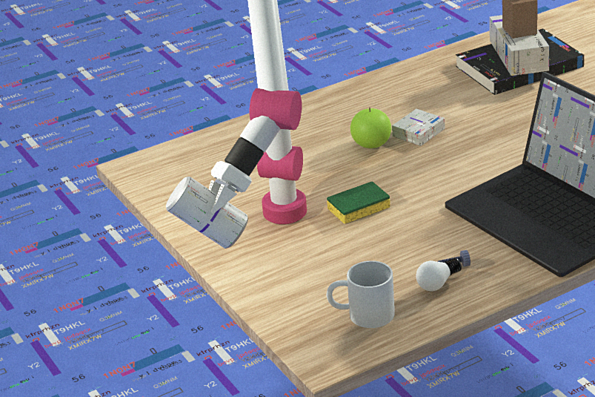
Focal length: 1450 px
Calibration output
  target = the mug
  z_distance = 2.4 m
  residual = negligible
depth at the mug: 2.4 m
